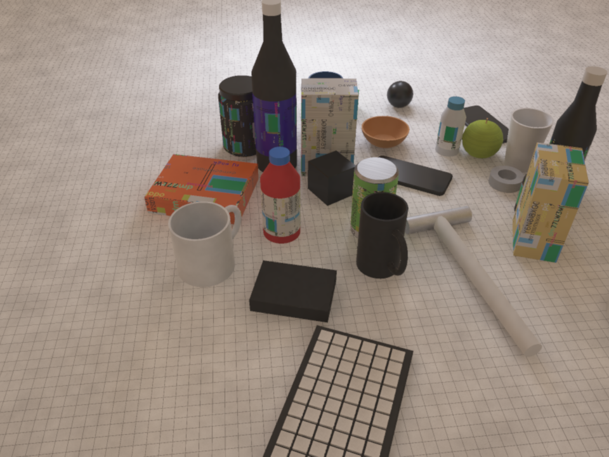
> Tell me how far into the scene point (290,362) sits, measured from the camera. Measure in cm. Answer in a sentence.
Point (290,362) sits about 72.7 centimetres away.
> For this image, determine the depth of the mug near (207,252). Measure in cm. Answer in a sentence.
It's about 78.5 centimetres away.
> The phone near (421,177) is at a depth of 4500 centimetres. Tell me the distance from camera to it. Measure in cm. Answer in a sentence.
I think there's been a mix-up: it looks like 102.2 centimetres, not 4500 centimetres.
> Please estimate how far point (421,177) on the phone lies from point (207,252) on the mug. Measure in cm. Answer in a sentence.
It's about 43.7 centimetres.
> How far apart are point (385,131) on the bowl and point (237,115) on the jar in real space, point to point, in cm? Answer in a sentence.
I'd say 30.9 centimetres.
